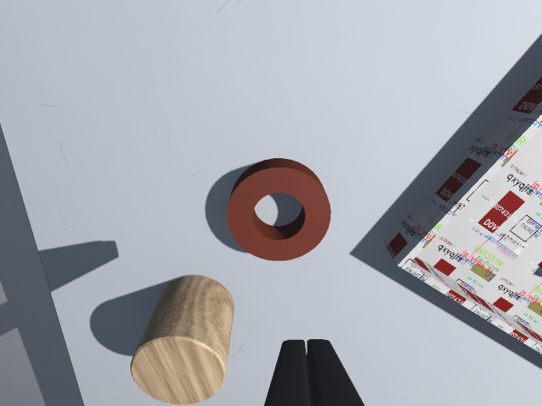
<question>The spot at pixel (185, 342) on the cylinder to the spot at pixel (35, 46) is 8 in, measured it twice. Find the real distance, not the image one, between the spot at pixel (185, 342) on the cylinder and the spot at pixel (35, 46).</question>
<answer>8 in</answer>
